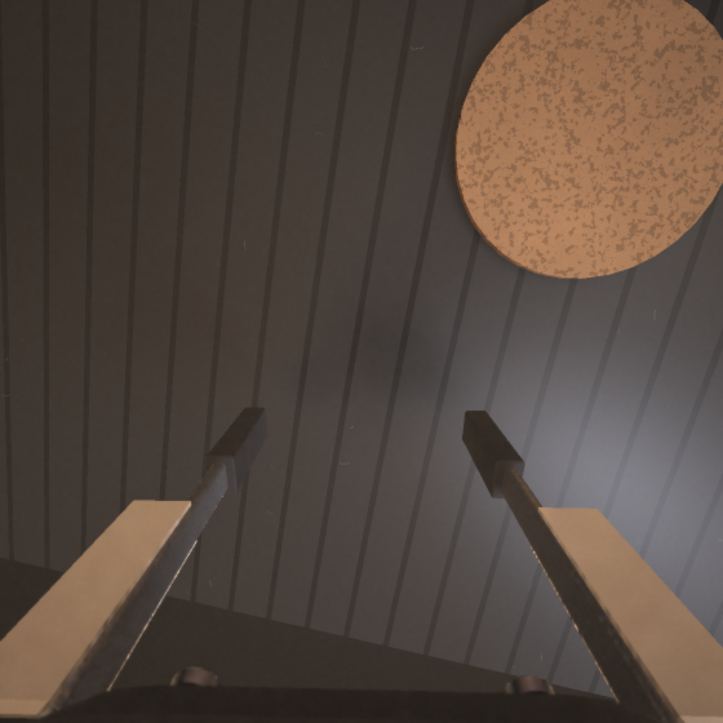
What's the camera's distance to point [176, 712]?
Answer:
0.029 metres
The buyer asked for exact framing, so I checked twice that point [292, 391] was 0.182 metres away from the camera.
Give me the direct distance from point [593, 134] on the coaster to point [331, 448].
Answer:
0.185 metres
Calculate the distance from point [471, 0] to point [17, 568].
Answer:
1.66 metres
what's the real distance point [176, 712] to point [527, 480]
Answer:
0.182 metres
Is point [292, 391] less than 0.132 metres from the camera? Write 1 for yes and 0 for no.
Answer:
0
